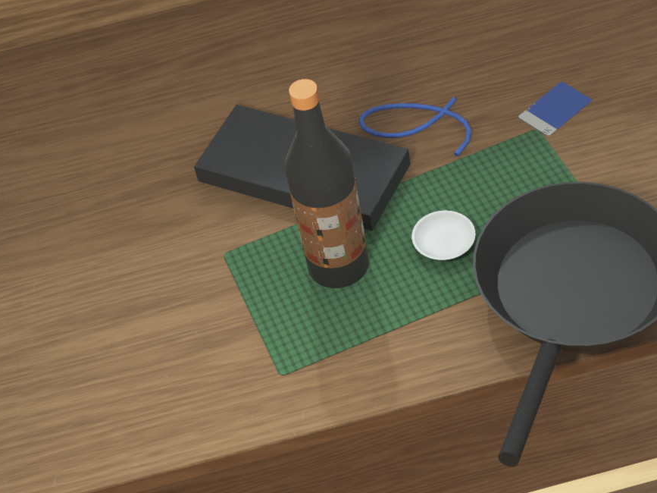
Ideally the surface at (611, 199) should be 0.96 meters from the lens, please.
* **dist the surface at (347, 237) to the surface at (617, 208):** 0.33 meters
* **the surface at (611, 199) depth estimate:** 1.68 meters
